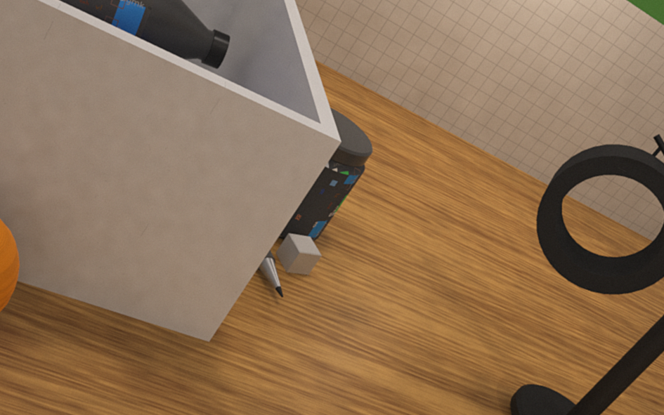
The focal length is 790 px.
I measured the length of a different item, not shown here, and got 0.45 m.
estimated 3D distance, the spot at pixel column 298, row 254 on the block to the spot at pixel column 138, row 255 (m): 0.183
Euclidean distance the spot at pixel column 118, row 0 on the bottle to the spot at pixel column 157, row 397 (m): 0.306
